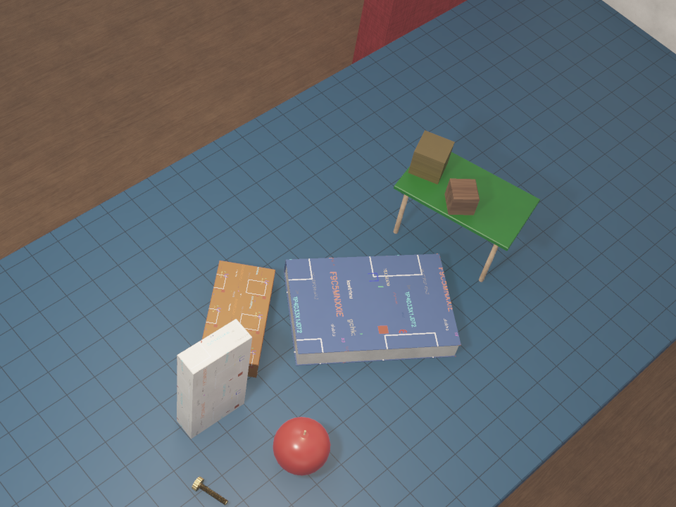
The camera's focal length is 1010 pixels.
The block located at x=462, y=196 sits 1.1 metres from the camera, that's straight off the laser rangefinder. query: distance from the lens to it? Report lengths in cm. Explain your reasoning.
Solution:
Depth = 110.0 cm (as stated)
There's nothing to calculate: the depth is 110.0 cm.
